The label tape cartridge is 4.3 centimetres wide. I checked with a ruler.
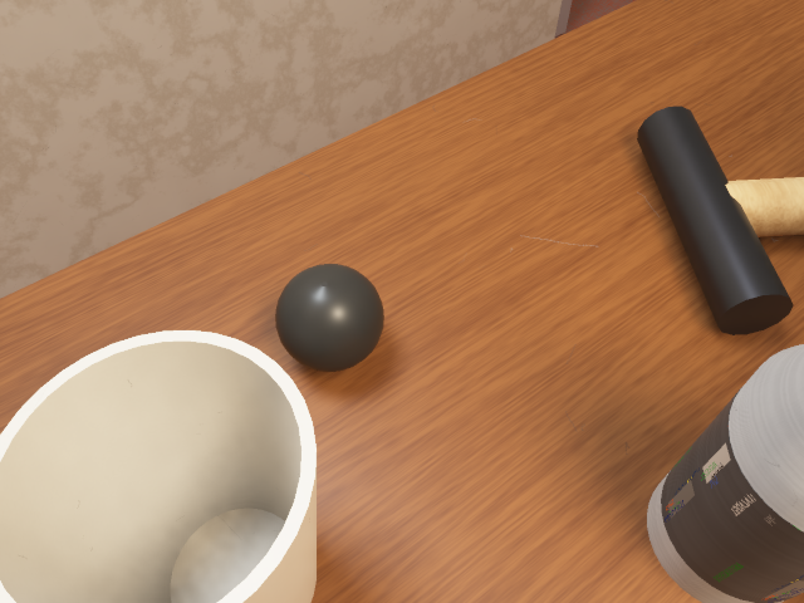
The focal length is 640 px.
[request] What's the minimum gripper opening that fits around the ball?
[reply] 3.8 centimetres
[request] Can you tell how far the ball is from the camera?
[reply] 21.7 centimetres
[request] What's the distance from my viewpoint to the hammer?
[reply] 25.6 centimetres
